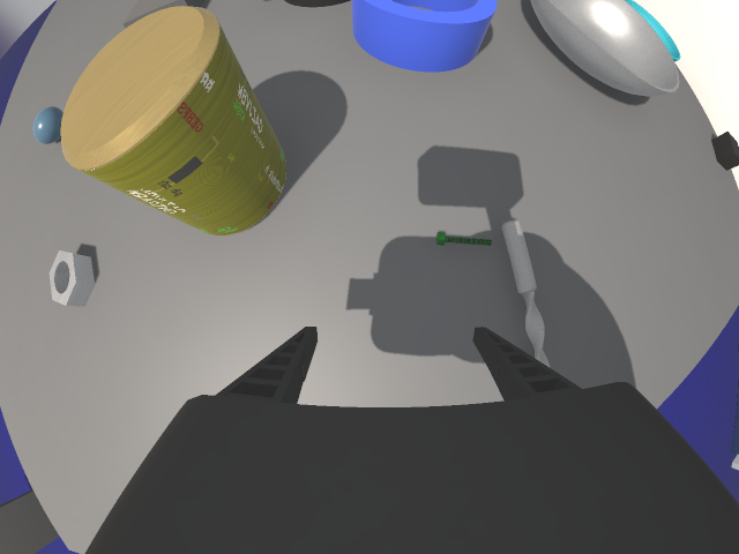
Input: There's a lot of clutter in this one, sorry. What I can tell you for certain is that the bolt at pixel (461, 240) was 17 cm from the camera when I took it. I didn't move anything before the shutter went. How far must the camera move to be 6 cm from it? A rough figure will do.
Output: That comes to 11 cm.
